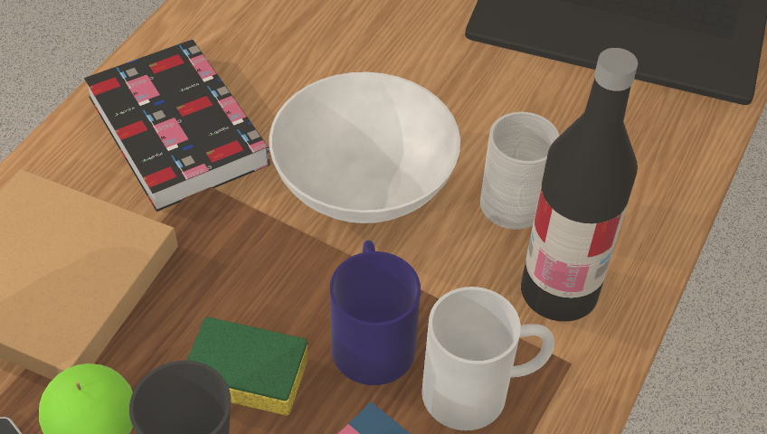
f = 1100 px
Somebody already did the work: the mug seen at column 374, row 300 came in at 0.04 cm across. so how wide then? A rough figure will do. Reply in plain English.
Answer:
That 0.04 cm doesn't fit this picture. I'd estimate 8 cm.
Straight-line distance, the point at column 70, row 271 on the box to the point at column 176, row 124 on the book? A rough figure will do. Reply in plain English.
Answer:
About 21 cm, straight-line.
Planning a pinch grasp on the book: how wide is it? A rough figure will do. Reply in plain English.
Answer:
I'd estimate 13 cm.
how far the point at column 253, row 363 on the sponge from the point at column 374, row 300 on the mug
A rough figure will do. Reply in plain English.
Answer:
About 13 cm, straight-line.
